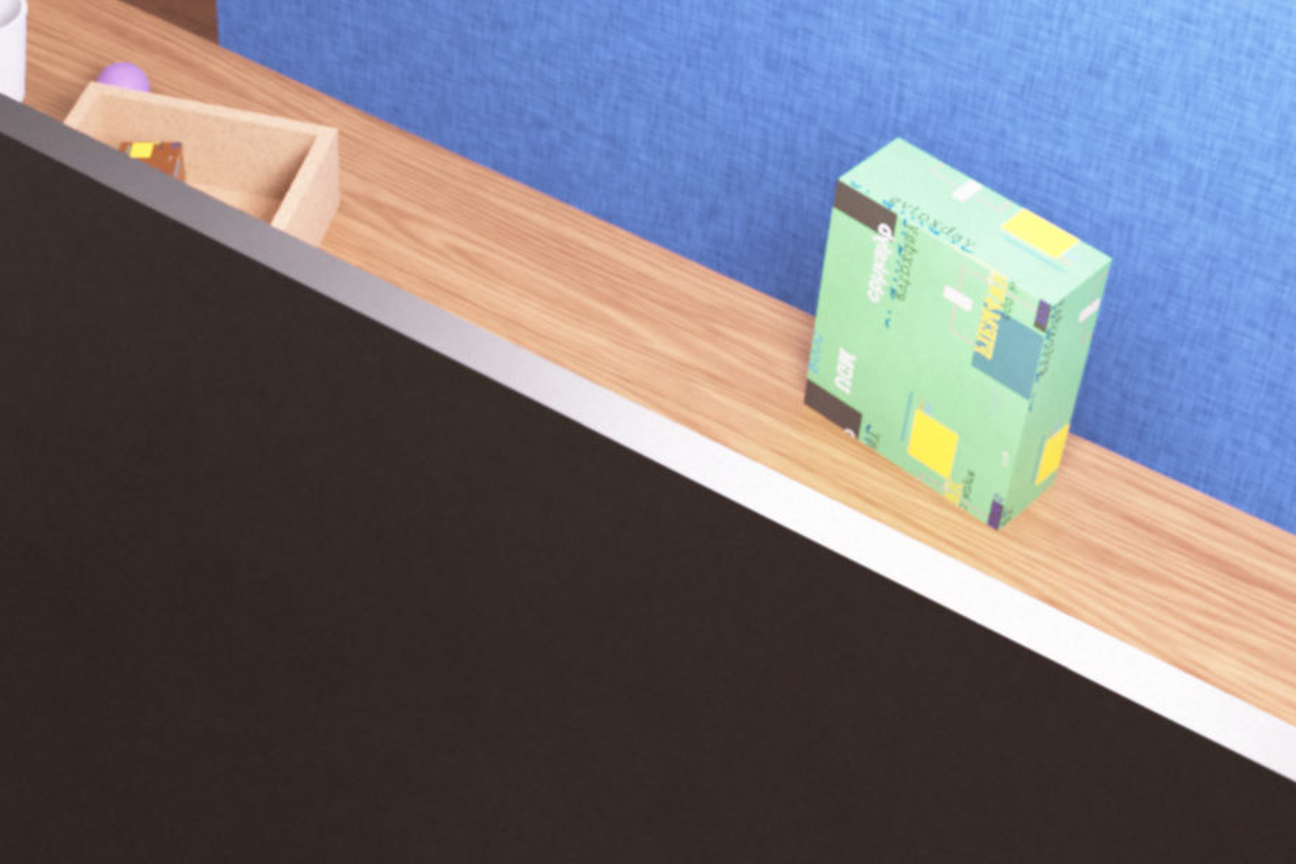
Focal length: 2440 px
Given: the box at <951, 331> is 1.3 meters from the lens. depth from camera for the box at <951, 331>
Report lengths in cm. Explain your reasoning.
Depth ≈ 130.0 cm (given)
No estimate is needed, so the answer is 130.0 cm.
